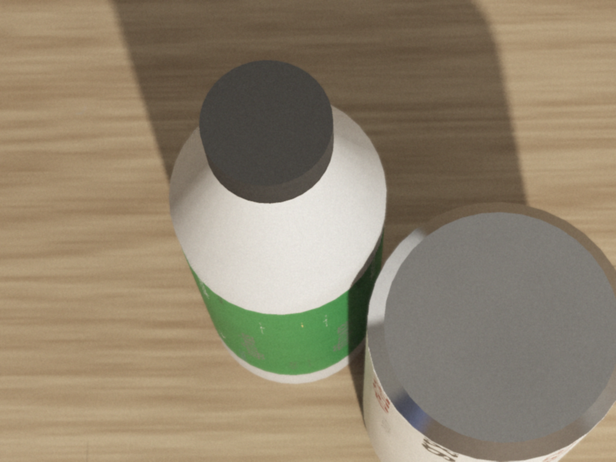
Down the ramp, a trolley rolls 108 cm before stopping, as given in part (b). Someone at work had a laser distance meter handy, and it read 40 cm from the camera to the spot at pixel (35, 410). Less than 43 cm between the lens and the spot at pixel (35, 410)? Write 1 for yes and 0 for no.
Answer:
1
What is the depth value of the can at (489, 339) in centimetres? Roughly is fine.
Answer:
30 cm
